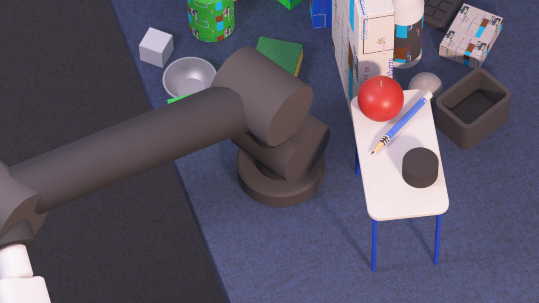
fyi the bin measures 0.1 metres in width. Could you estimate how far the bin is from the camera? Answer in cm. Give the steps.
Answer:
Real span = 10.0 cm (given)
Endpoints: (442, 132), (503, 84)
Apparent span = √((503 − 442)² + (132 − 84)²) = 78 px
Focal length ≈ 2420 px
Depth = focal length × real span ÷ apparent span = 2420 × 10.0 ÷ 78 = 310.3 cm
